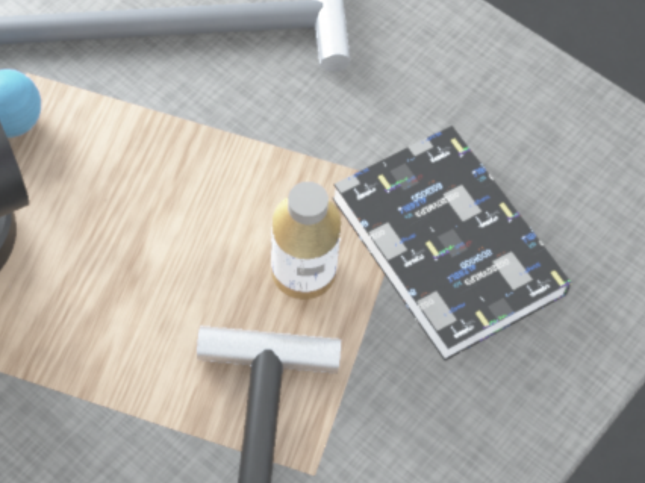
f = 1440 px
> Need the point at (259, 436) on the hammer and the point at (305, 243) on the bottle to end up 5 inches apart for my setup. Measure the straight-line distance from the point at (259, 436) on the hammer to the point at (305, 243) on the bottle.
5.9 inches
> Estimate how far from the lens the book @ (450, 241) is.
45.7 inches
